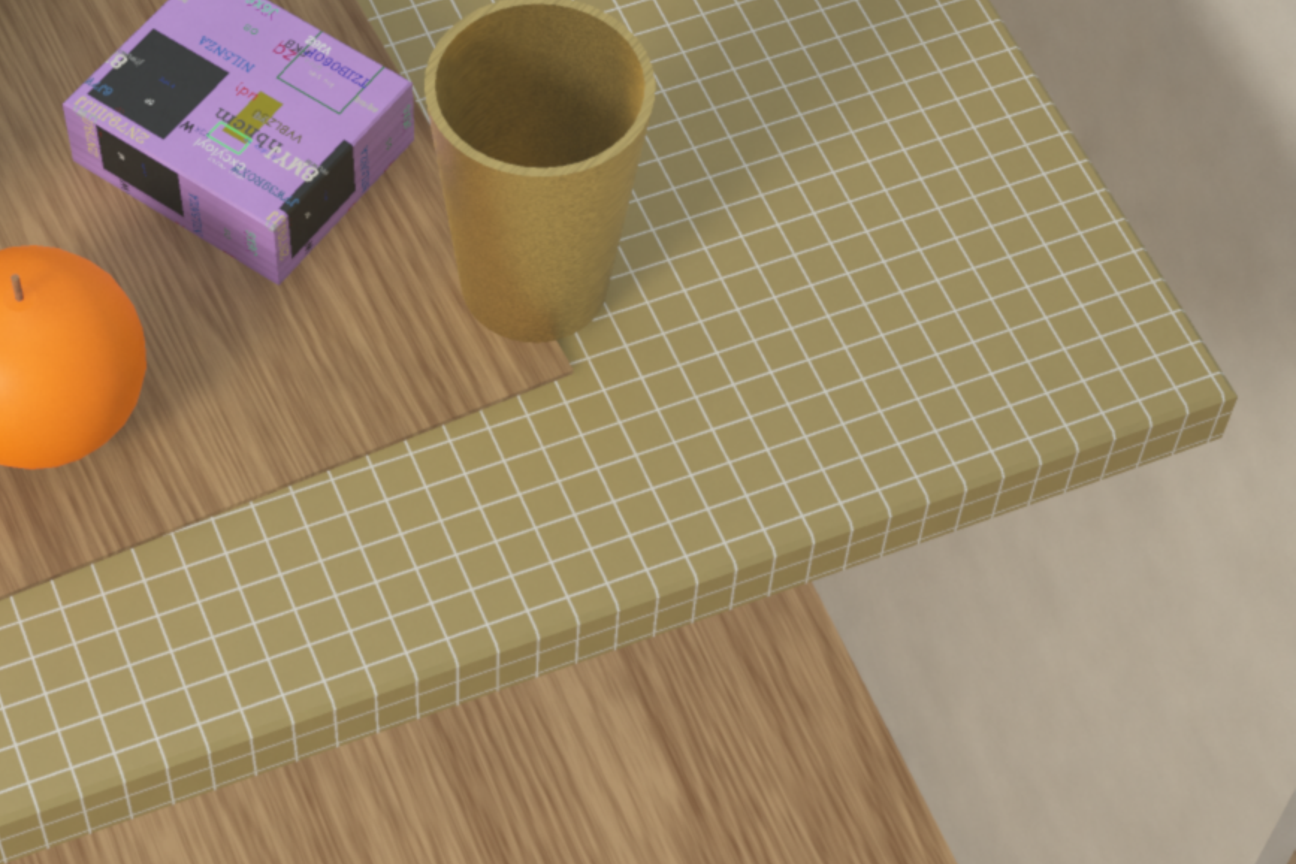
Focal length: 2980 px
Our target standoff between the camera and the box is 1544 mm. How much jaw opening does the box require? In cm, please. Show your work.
Depth ≈ 94.0 cm
Endpoints: (121, 48), (363, 194)
Size in the image = √((363 − 121)² + (194 − 48)²) = 283 px
Actual size = depth × size in the image / focal length = 94.0 × 283 / 2980 = 8.9 cm
